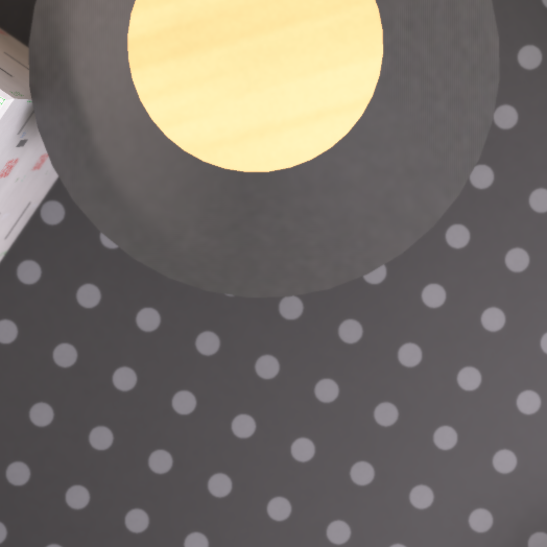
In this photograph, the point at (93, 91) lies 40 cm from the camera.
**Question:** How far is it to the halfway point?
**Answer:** That comes to 20 cm.

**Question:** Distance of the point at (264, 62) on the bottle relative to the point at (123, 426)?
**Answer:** I get 31.7 cm.

